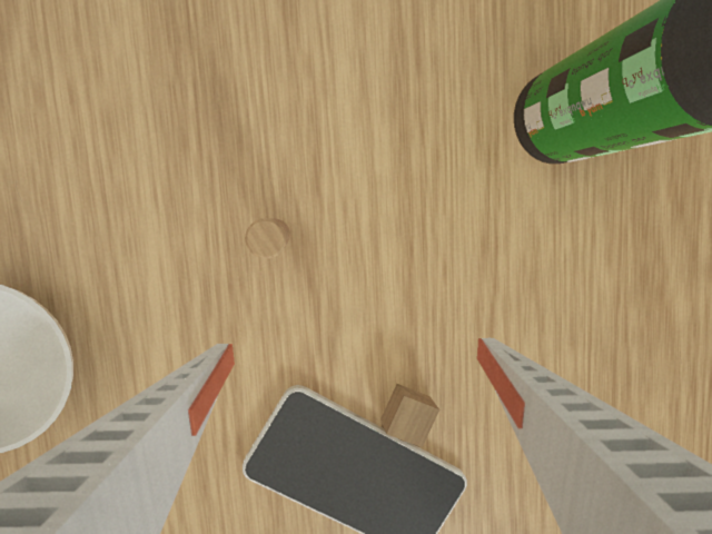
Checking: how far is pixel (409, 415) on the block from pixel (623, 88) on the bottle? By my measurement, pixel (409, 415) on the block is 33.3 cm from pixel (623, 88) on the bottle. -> It comes to 33.3 cm.
